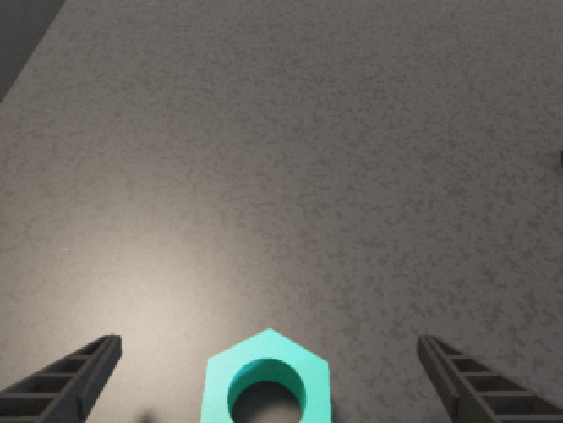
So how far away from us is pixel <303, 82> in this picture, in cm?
About 28.2 centimetres.

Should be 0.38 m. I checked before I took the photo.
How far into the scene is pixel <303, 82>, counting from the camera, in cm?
38 centimetres.

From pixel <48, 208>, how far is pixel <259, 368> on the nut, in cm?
About 17.3 centimetres.

